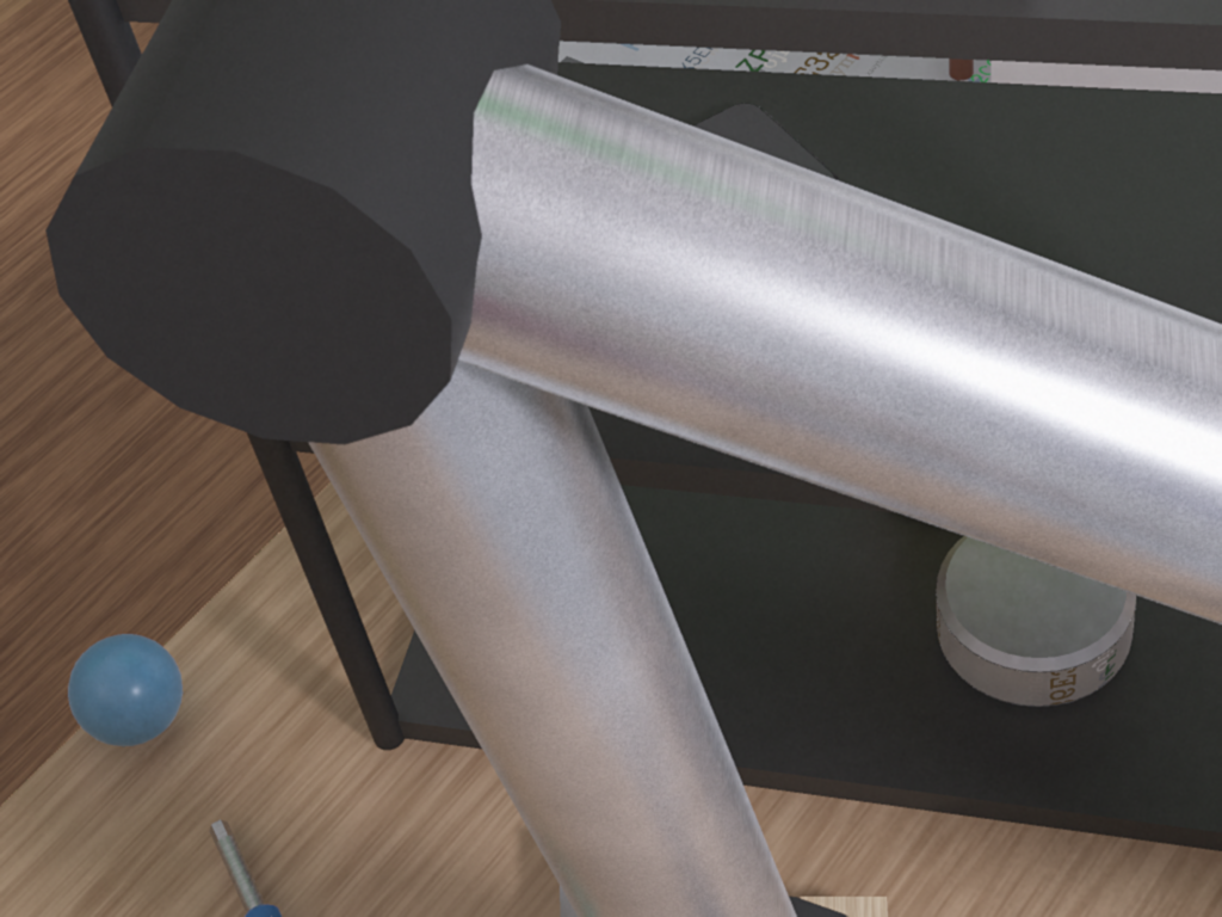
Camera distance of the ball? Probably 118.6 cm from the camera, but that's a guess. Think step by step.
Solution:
Physical span ≈ 5.0 cm
Opposite edges: (68, 690), (181, 690)
Apparent span = 181 - 68 = 113 px
Focal length ≈ 2030 px
Depth = focal length × physical span / apparent span = 2030 × 5.0 / 113 = 89.8 cm
